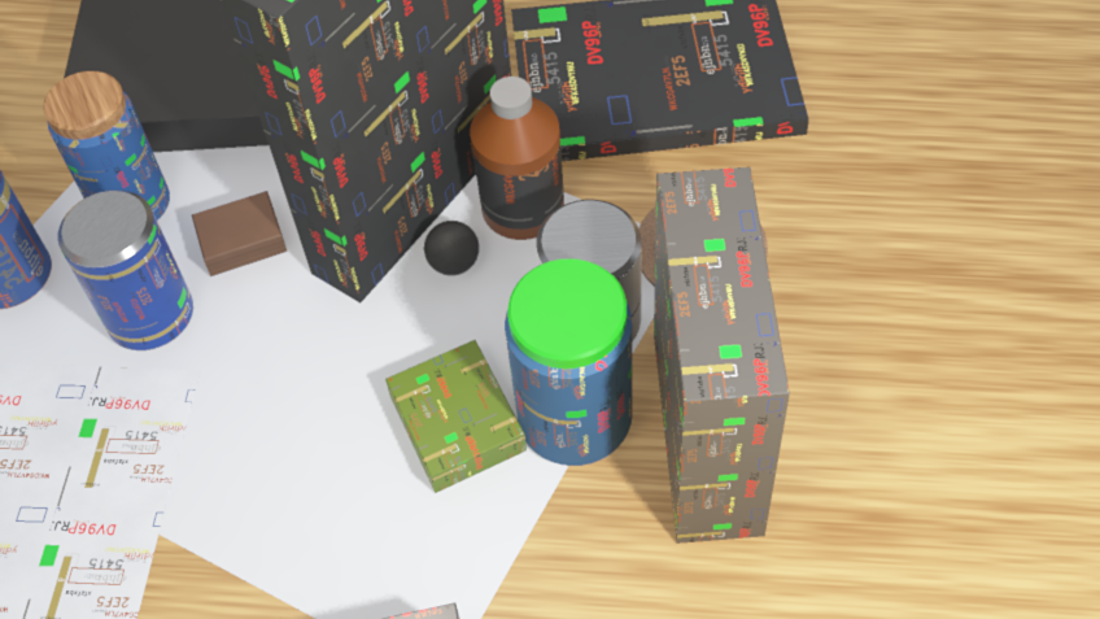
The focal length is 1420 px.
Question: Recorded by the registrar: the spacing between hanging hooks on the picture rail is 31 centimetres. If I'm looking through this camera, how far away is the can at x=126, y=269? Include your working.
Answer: Real size ≈ 6.4 cm
Edges: (84, 291), (169, 249)
Size in the image = √((169 − 84)² + (291 − 249)²) = 95 px
Depth = focal length × real size ÷ size in the image = 1420 × 6.4 ÷ 95 = 95.7 cm
